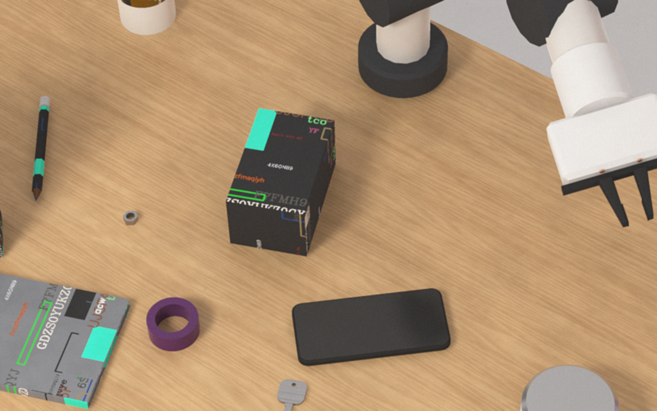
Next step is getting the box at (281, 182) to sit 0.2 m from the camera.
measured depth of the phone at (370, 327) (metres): 1.66
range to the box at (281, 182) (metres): 1.7
